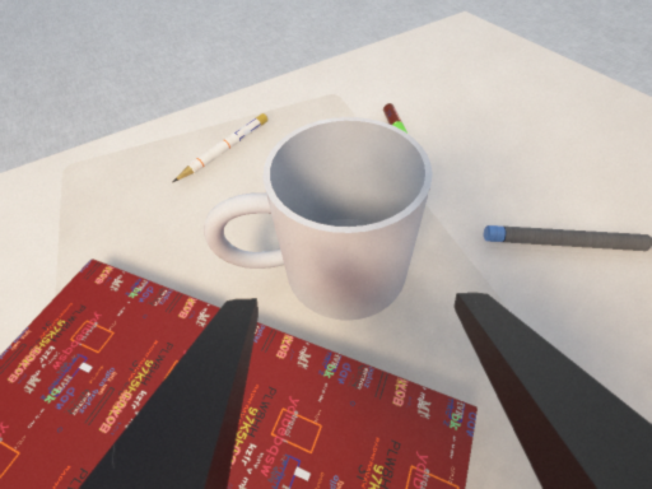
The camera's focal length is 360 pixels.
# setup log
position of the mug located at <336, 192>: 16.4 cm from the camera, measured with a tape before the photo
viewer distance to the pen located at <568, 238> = 16.2 cm
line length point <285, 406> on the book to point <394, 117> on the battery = 17.4 cm
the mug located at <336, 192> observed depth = 16.4 cm
